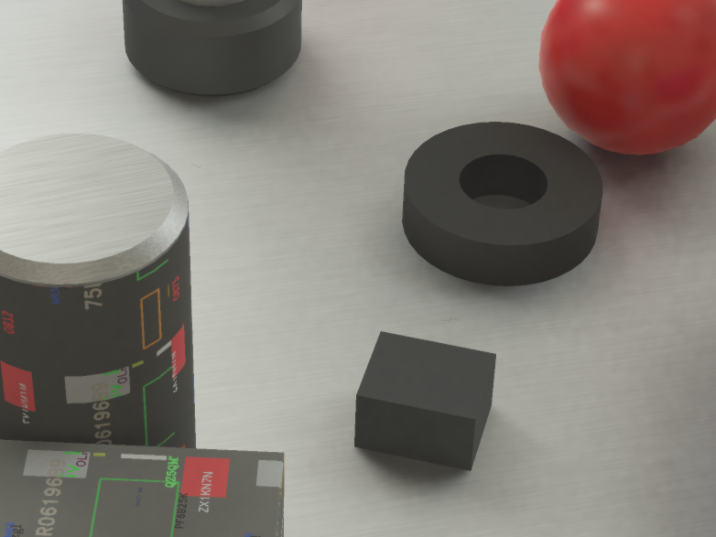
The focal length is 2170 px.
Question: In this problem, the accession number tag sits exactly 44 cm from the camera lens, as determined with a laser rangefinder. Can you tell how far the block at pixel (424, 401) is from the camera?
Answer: Approximately 68.7 cm.

